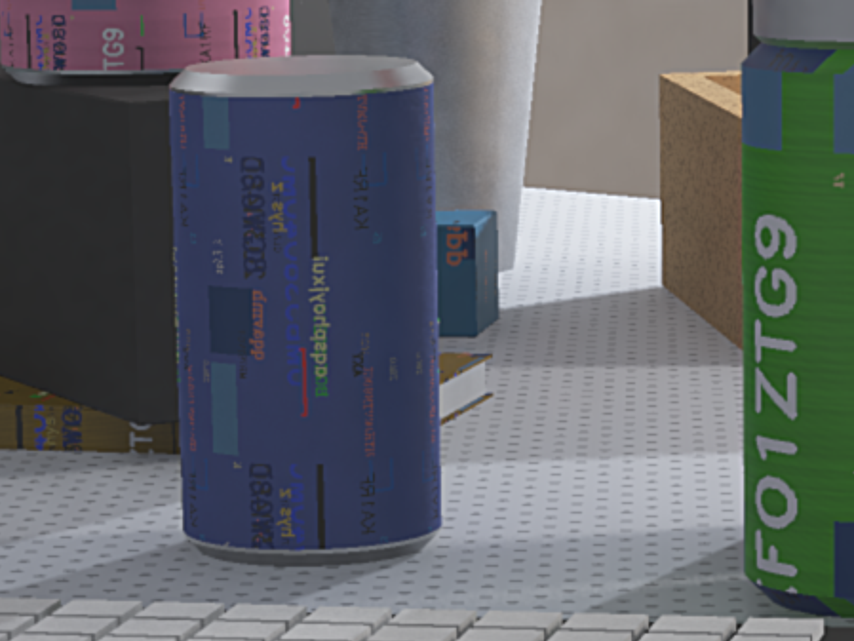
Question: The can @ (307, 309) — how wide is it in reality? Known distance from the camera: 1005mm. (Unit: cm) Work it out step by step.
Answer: Distance from the camera = 100.5 cm, as given
Edges: (177, 314), (435, 307)
Apparent size = √((435 − 177)² + (314 − 307)²) = 258 px
Focal length ≈ 4610 px
True size = distance from the camera × apparent size / focal length = 100.5 × 258 / 4610 = 5.6 cm
